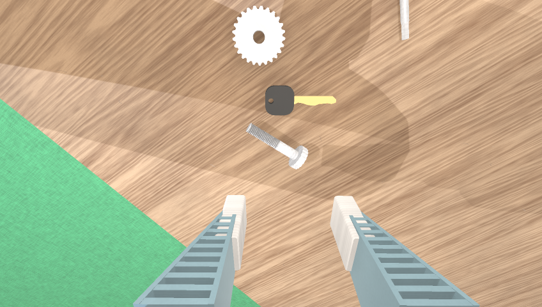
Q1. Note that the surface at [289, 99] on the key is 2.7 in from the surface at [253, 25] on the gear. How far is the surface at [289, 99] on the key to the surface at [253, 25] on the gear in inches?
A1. 2.7

